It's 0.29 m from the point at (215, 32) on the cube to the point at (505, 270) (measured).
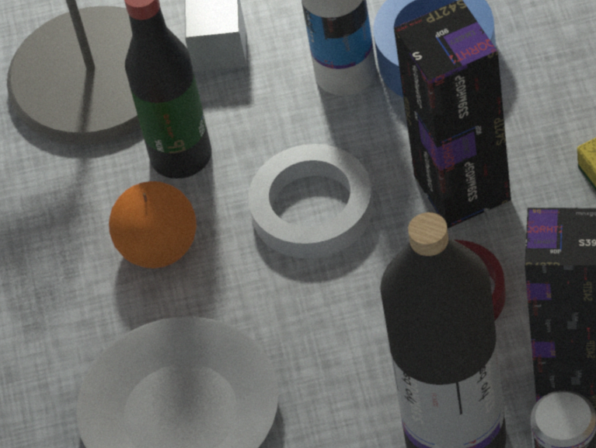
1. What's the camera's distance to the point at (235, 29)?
1.94 m
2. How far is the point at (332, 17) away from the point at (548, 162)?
0.19 m
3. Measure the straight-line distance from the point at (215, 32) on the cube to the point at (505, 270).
0.29 m
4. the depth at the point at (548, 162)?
1.88 m
